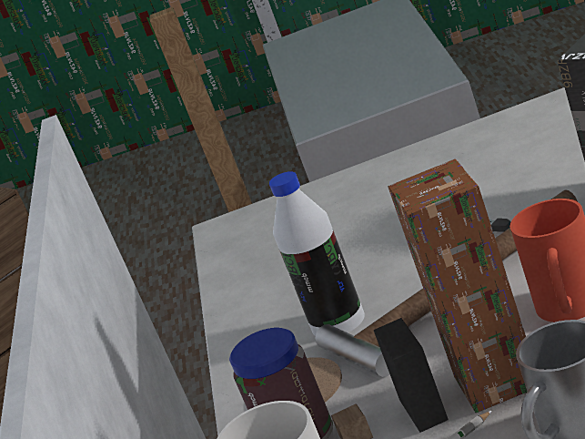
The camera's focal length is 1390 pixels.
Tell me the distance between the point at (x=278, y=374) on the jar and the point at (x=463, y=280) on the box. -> approx. 195 mm
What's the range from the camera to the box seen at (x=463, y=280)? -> approx. 1252 mm
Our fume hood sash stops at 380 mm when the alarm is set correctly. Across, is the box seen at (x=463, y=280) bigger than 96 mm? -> no
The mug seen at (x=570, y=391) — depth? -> approx. 1193 mm
